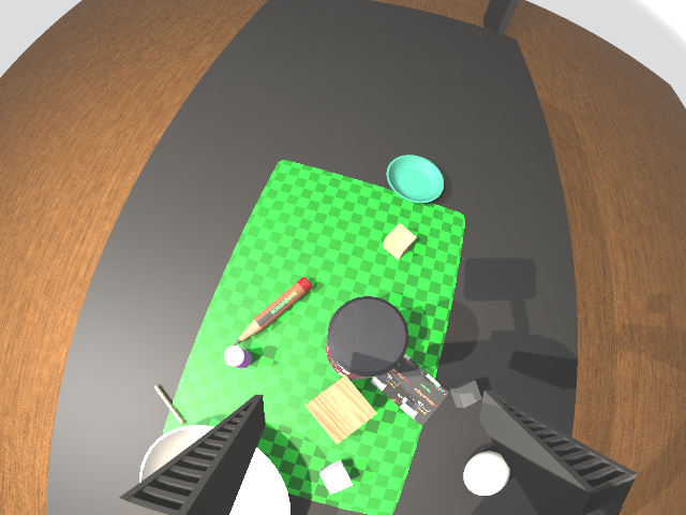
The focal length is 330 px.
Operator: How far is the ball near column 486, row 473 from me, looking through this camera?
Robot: 0.286 meters
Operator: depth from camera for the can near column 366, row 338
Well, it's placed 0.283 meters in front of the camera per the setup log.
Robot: 0.283 meters
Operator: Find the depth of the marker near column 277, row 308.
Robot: 0.381 meters
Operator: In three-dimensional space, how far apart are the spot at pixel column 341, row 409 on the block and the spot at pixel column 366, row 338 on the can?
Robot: 0.09 meters
